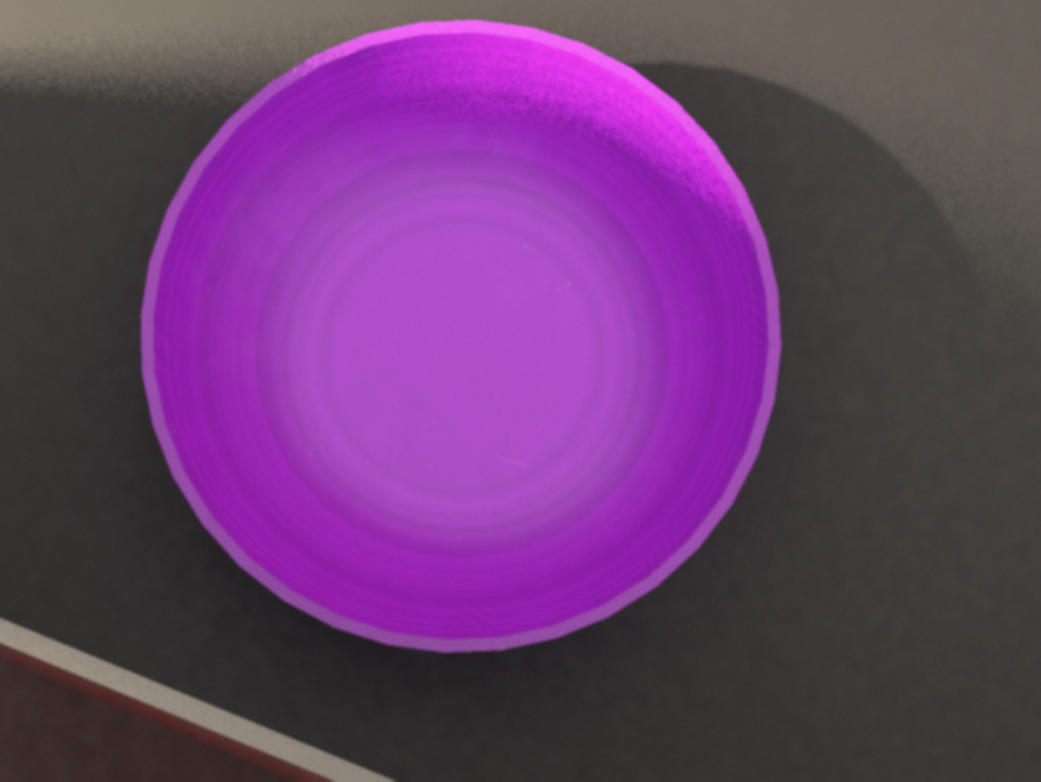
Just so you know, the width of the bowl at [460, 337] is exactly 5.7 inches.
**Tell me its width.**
5.7 inches

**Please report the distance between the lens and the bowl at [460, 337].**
33.2 inches

